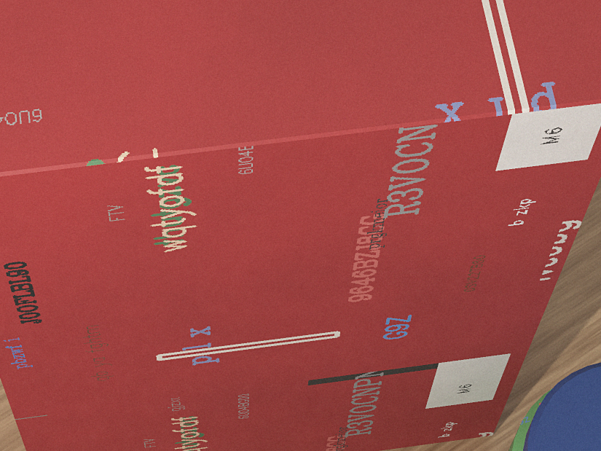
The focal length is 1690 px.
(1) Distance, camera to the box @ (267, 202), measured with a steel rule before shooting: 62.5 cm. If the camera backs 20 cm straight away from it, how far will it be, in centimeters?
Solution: 82.5 cm
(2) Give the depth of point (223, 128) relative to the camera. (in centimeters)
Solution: 58.5 cm
